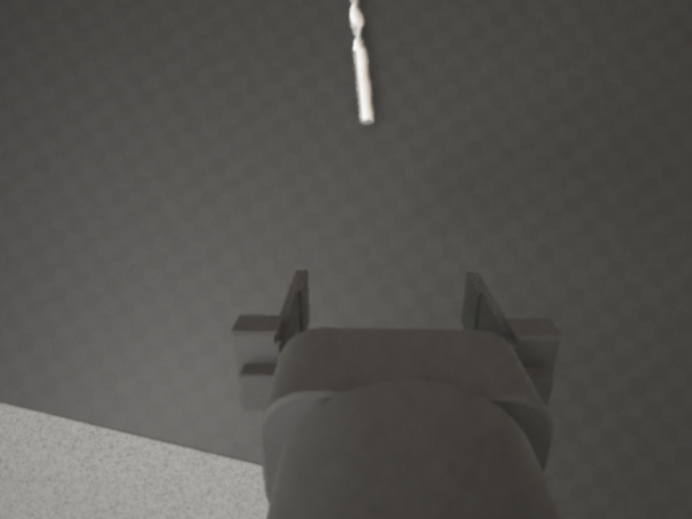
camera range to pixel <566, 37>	26.5 cm
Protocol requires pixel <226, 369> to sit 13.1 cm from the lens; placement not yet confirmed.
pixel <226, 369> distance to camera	26.4 cm
